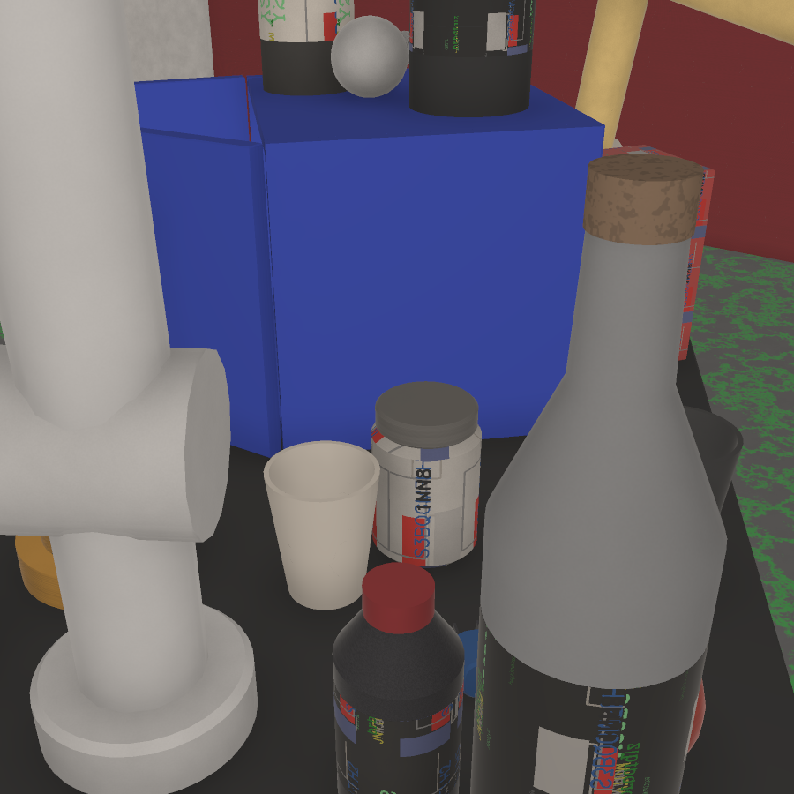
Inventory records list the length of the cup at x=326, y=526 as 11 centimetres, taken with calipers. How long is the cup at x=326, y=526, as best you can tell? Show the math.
Real size ≈ 11.0 cm (as stated)
Answer: 11.0 cm
